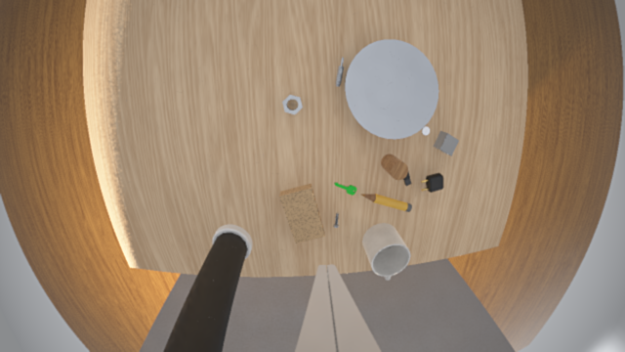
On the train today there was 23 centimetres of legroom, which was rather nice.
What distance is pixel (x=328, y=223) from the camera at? 51.8 centimetres
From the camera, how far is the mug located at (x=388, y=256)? 52.7 centimetres
